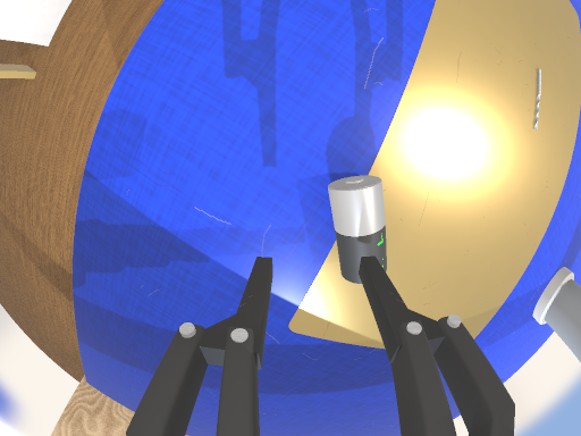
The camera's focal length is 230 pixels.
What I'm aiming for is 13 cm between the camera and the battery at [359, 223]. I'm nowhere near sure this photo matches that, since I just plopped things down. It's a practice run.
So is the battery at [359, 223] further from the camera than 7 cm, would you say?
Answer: yes
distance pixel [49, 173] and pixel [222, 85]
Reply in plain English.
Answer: My estimate is 153.6 cm.
